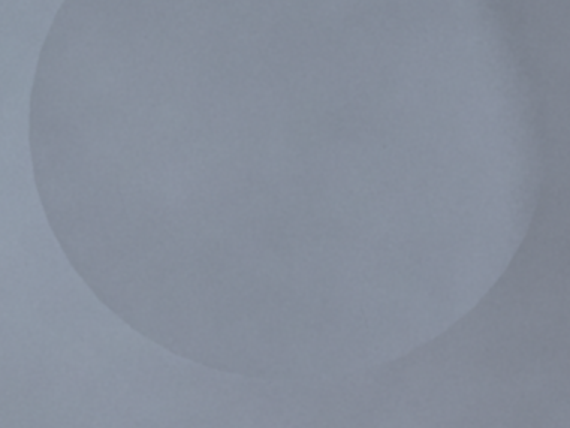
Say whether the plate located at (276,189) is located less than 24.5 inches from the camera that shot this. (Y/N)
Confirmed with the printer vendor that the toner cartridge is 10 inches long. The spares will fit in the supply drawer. Y.
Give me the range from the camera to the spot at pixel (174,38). About 19.6 inches from the camera.
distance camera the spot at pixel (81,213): The spot at pixel (81,213) sits about 19.2 inches away.
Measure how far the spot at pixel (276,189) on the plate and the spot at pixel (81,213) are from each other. Straight line: 1.8 inches.
